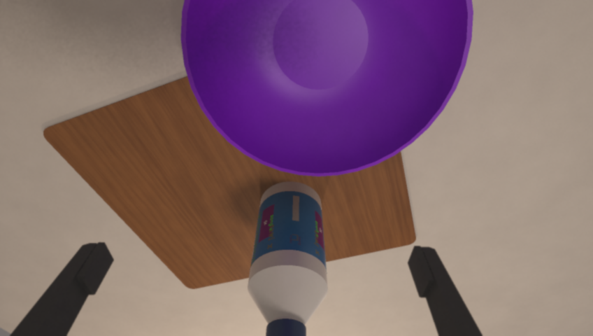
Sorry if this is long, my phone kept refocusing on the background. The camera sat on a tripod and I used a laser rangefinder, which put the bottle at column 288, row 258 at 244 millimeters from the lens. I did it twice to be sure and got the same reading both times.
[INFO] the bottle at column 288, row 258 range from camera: 244 millimeters
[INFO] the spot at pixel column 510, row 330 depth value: 503 millimeters
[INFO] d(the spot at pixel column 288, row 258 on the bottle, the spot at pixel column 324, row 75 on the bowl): 149 millimeters
